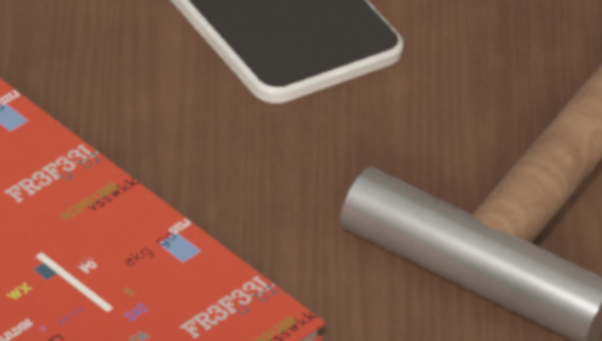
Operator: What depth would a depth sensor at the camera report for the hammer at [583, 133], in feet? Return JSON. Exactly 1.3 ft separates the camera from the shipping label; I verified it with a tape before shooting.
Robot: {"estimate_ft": 5}
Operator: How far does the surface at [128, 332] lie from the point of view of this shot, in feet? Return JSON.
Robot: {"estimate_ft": 5}
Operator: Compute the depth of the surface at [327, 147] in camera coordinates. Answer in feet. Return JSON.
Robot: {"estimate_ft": 5}
